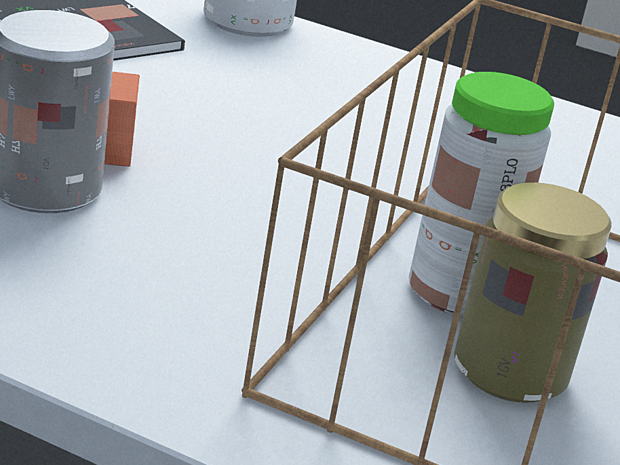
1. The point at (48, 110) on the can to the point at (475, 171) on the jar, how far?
It comes to 257 millimeters.
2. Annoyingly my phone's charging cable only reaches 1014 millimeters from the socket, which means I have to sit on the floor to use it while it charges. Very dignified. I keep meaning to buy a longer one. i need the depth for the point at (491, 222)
The depth is 712 millimeters.
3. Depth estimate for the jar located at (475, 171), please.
Looks like 746 millimeters.
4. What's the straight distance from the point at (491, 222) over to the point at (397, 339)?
It comes to 97 millimeters.
